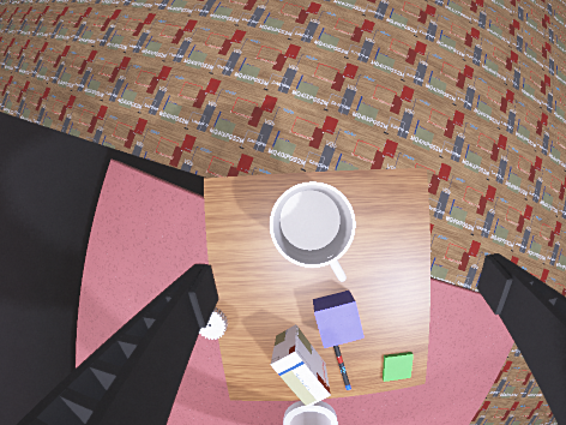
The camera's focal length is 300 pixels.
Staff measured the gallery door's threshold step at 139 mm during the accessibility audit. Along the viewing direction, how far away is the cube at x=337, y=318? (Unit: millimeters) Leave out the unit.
364

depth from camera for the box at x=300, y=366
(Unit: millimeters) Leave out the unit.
333

